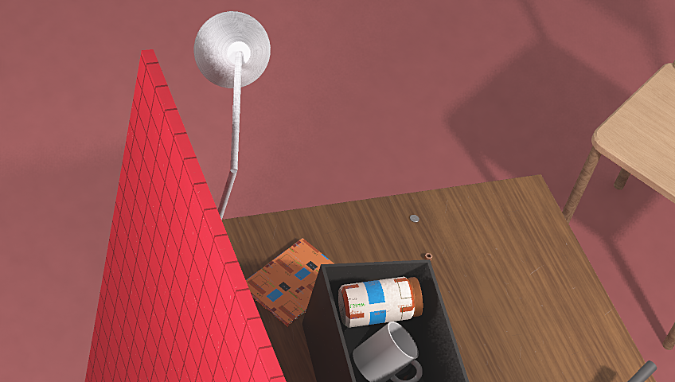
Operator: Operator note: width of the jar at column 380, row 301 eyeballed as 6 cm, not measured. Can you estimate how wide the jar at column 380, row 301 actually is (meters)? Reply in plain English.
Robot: 0.07 m
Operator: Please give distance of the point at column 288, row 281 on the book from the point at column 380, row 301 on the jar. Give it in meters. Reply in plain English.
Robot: About 0.27 m.
